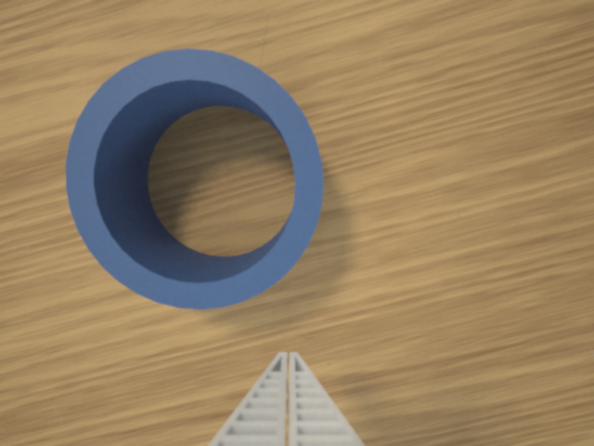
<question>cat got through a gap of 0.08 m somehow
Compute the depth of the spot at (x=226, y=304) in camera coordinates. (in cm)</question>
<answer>14.1 cm or so.</answer>
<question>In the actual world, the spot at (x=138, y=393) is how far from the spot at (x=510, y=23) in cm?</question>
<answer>approx 26.9 cm</answer>
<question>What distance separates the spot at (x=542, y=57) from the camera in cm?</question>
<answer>Roughly 17.3 cm.</answer>
